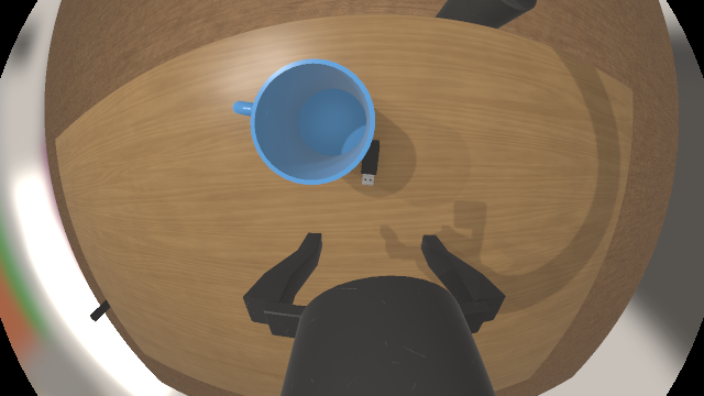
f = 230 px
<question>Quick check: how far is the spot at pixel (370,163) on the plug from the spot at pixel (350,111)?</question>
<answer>Just about 5.7 cm.</answer>
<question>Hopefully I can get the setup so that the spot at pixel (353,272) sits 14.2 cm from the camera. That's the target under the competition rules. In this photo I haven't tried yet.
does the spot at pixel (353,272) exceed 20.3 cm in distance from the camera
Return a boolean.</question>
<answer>True</answer>
